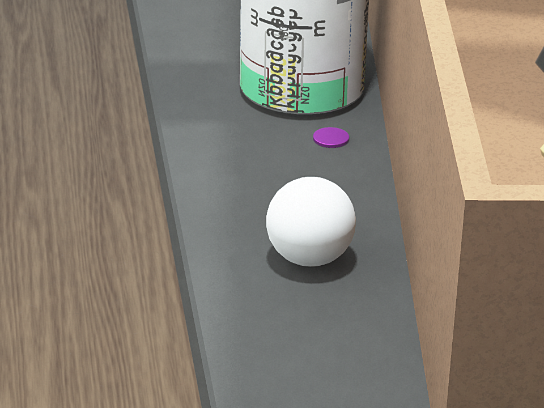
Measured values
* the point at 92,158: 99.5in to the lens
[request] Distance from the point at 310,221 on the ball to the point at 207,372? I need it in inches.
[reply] 3.2in
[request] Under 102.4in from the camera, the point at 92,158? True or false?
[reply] True
